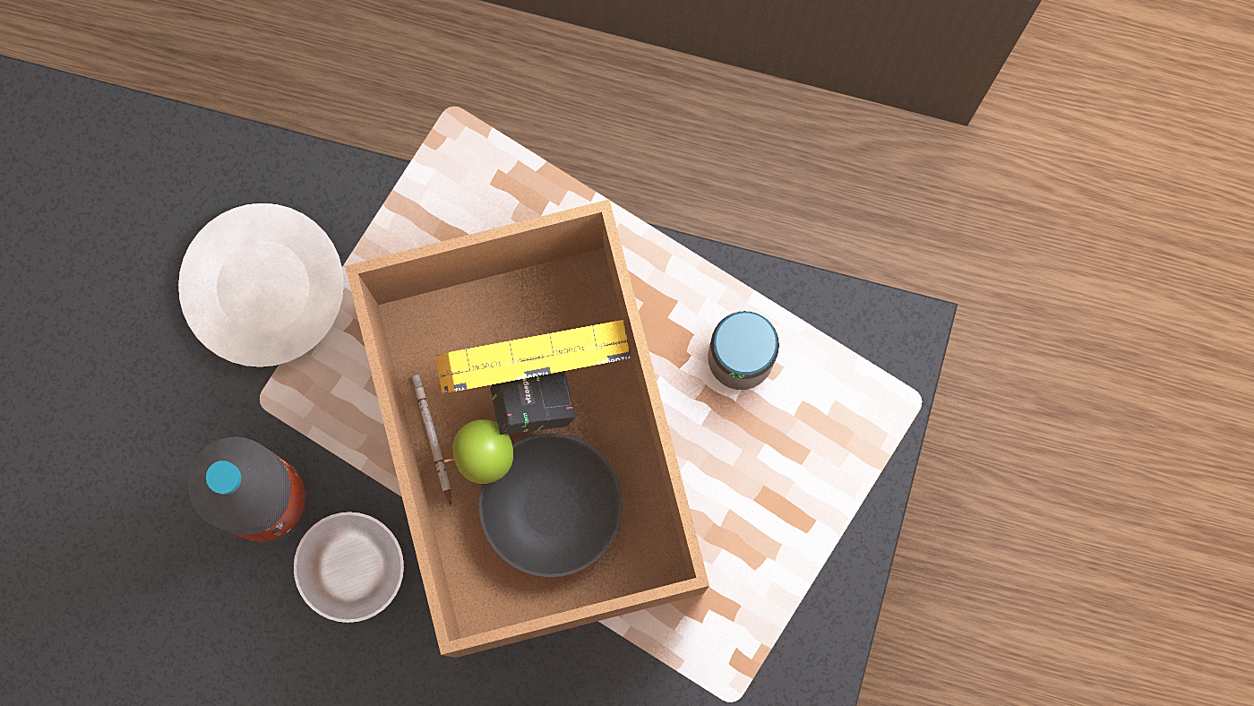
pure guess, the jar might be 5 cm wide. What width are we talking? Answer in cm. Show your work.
Distance ≈ 275.3 cm
Edges: (710, 342), (776, 358)
Size in the image = sqrt((776 - 710)^2 + (358 - 342)^2) = 68 px
Focal length ≈ 2800 px
Actual size = distance * size in the image / focal length = 275.3 * 68 / 2800 = 6.7 cm
